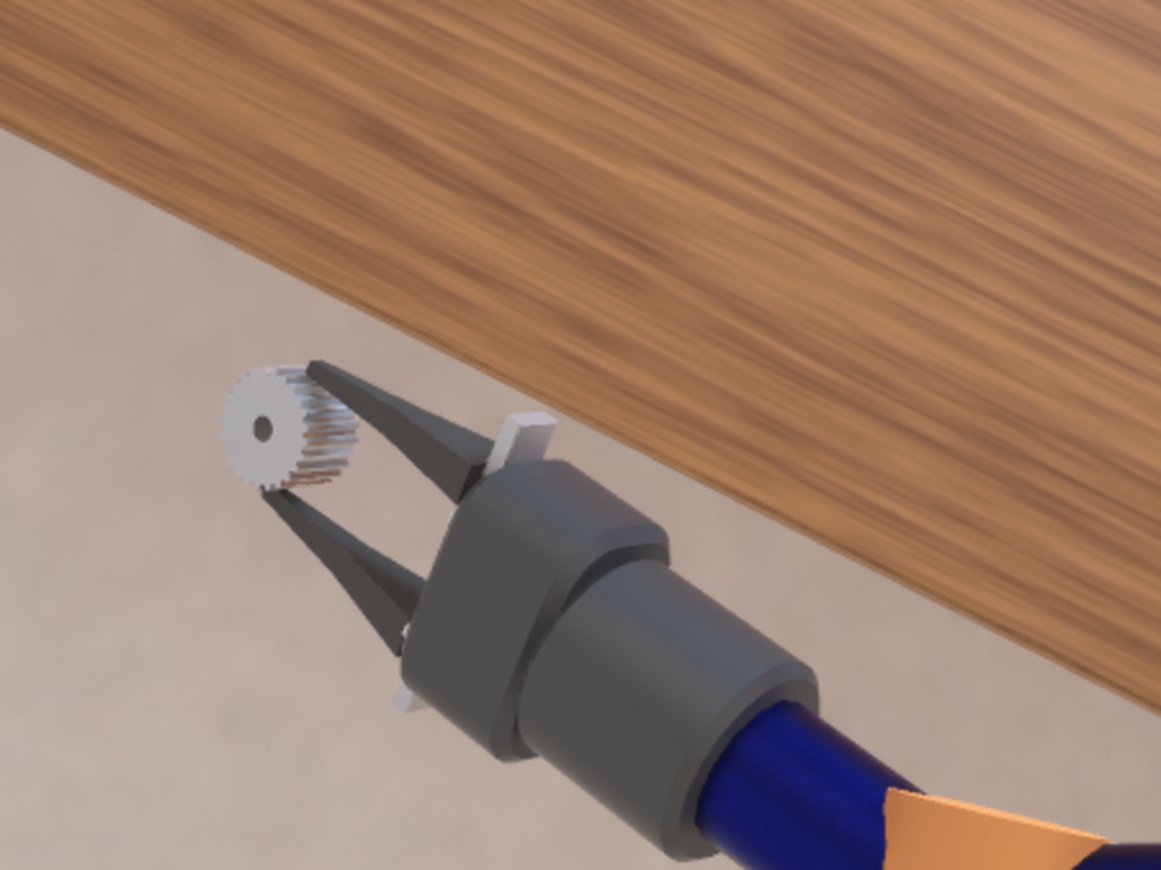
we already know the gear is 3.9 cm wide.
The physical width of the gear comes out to 3.9 cm.
